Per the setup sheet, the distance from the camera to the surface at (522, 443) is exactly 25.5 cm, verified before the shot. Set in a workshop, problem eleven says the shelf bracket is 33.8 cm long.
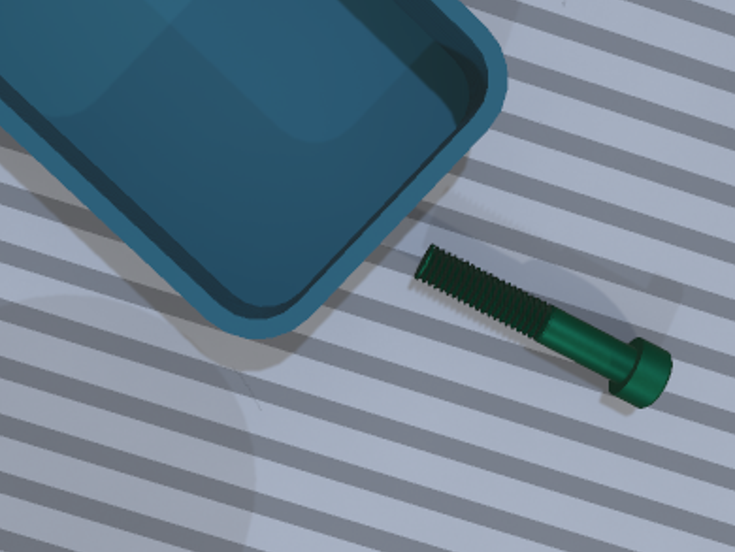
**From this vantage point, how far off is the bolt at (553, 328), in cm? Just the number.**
24.1

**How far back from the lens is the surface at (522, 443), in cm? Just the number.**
25.5

